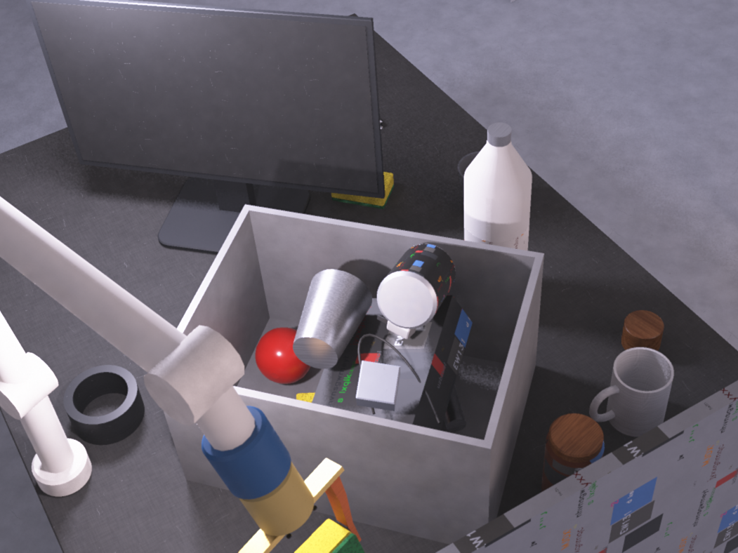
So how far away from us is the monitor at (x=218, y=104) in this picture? Approximately 1582 mm
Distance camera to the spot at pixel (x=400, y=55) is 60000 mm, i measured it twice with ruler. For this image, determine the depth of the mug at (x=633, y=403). Approximately 1377 mm
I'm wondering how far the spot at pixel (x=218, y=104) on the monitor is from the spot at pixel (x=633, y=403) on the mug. Approximately 718 mm
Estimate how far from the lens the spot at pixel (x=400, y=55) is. About 2038 mm, going by the photo. Is 60000 mm a typo?
